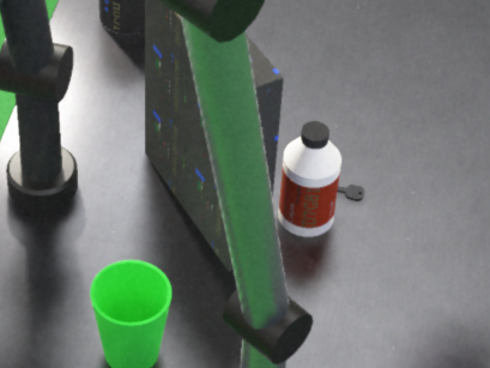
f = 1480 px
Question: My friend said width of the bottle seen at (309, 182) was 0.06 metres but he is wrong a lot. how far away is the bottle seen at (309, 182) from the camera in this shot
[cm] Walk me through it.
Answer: True size ≈ 6.2 cm
Opposite edges: (281, 175), (338, 182)
Apparent size = √((338 − 281)² + (182 − 175)²) = 57 px
Depth = focal length × true size / apparent size = 1480 × 6.2 / 57 = 161.0 cm
